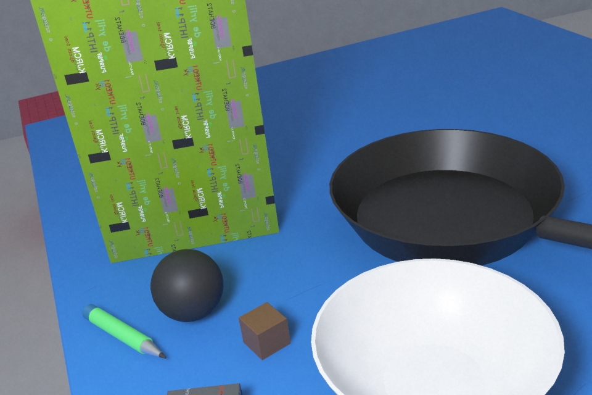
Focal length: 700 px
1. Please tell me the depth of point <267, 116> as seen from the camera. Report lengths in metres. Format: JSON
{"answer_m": 1.028}
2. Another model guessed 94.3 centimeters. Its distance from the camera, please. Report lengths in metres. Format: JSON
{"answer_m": 1.028}
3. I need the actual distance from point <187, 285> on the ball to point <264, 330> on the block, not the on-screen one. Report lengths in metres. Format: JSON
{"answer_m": 0.082}
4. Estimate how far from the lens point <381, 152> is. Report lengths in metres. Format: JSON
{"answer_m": 0.822}
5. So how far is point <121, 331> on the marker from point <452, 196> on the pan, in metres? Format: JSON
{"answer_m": 0.384}
